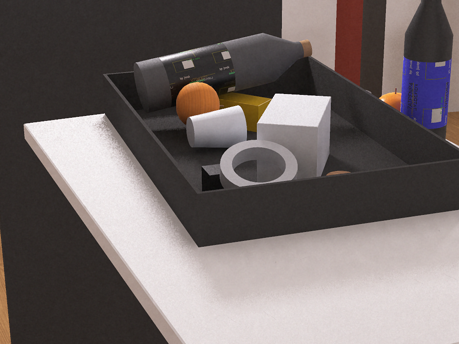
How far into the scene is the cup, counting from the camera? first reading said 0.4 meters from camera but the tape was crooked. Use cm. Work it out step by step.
Real size ≈ 5.9 cm
Endpoints: (212, 111), (221, 147)
Size in the image = √((221 - 212)² + (147 - 111)²) = 37 px
Focal length ≈ 1020 px
Depth = focal length × real size / size in the image = 1020 × 5.9 / 37 = 162.6 cm
